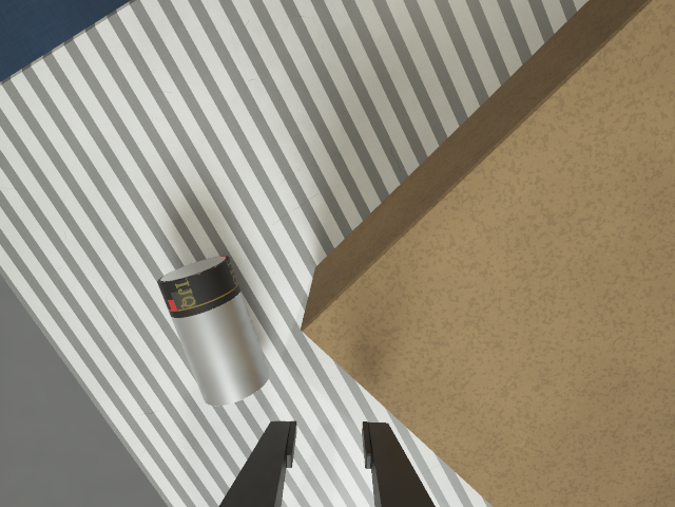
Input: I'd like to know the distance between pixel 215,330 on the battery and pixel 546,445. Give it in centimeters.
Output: About 13 centimeters apart.
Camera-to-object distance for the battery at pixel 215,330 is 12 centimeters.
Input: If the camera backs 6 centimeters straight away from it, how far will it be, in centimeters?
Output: That comes to 18 centimeters.
